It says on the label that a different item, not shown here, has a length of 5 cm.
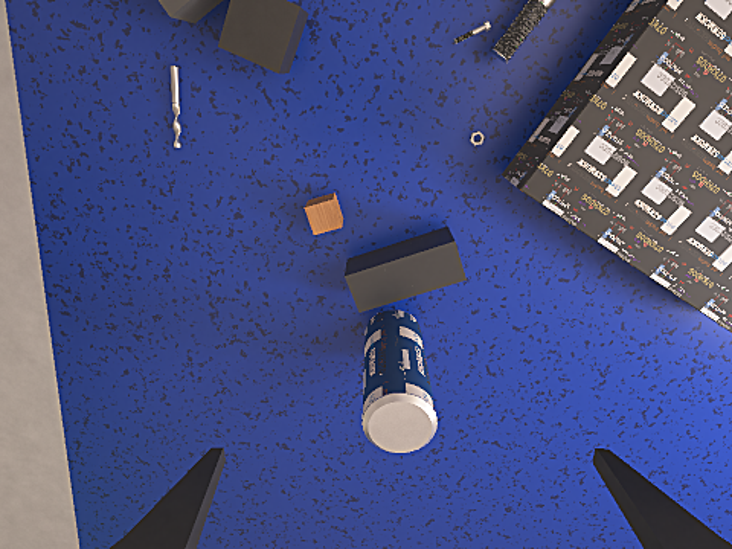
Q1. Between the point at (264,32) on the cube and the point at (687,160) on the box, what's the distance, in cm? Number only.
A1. 30.4

